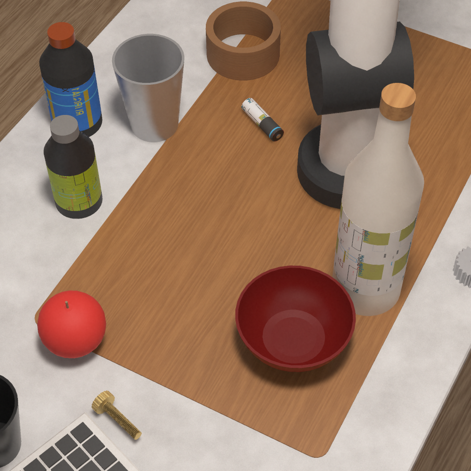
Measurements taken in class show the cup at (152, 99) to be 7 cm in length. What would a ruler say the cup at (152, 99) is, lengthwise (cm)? 7 cm
